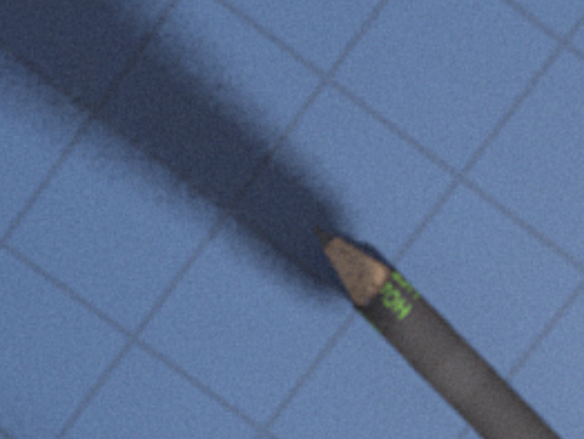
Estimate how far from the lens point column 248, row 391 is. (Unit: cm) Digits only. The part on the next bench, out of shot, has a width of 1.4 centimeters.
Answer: 22
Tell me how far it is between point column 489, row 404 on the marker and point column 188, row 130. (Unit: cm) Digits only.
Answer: 9
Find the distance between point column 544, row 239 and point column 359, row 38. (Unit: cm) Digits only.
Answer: 6
